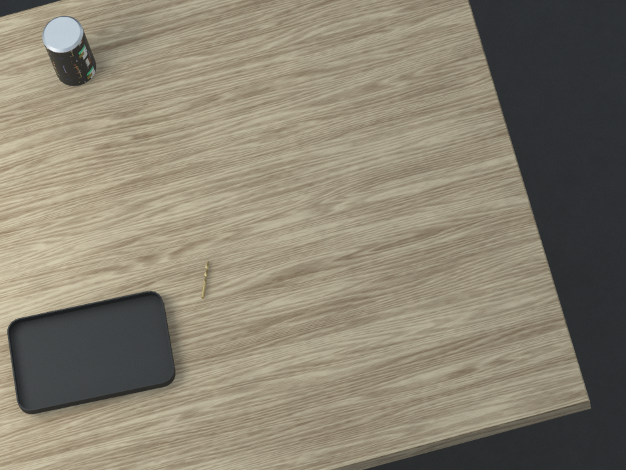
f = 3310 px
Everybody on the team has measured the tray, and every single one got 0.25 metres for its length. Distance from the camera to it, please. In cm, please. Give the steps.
True size ≈ 25.0 cm (as stated)
Edges: (12, 368), (169, 336)
Apparent size = sqrt((169 - 12)^2 + (368 - 336)^2) = 160 px
Depth = focal length * true size / apparent size = 3310 * 25.0 / 160 = 517.2 cm
